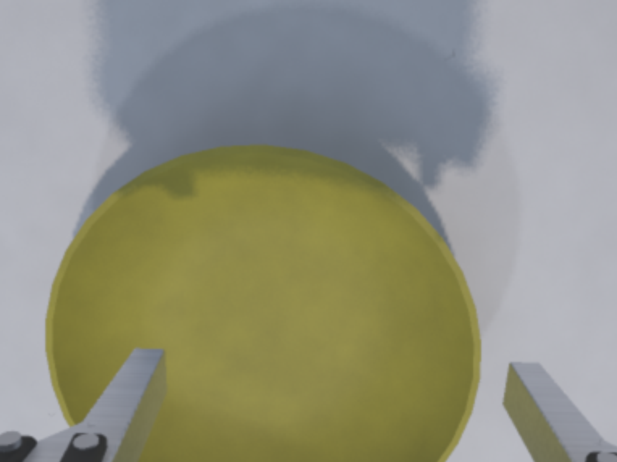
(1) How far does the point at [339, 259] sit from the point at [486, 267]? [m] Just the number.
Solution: 0.067
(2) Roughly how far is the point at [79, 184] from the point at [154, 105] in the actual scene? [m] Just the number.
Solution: 0.051
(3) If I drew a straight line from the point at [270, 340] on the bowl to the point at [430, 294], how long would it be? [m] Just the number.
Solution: 0.079
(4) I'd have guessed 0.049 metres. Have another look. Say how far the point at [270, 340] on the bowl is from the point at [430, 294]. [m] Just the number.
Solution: 0.079
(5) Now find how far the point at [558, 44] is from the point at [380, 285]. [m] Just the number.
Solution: 0.123
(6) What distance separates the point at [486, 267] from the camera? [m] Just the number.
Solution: 0.271
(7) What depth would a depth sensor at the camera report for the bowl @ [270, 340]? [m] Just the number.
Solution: 0.281
